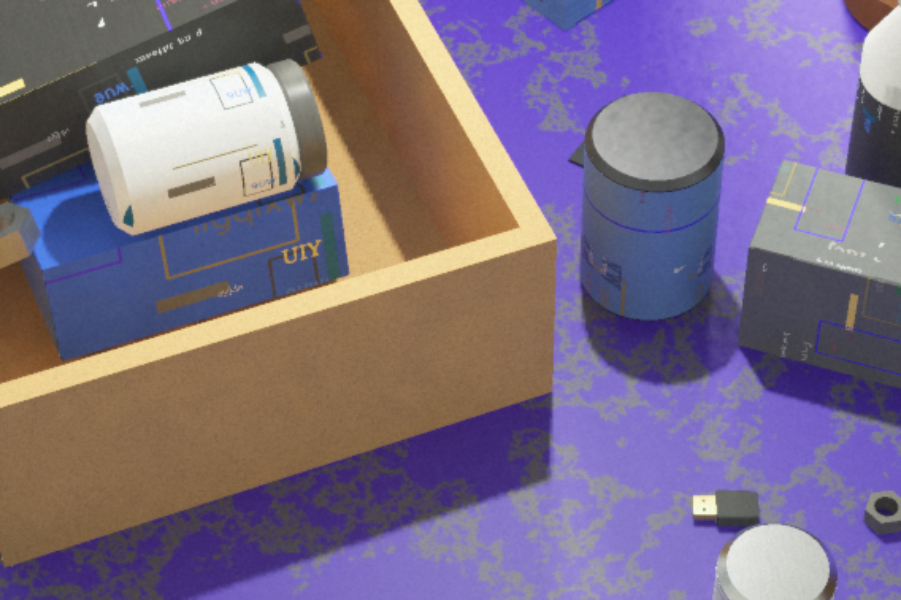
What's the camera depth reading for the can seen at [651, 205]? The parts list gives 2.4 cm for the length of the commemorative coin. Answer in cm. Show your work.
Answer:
Physical size ≈ 12.5 cm
Edge pixels: (647, 320), (656, 93)
Size in pixels = √((656 - 647)² + (320 - 93)²) = 227 px
Focal length ≈ 2500 px
Distance from the camera = focal length · physical size / size in pixels = 2500 · 12.5 / 227 = 137.7 cm
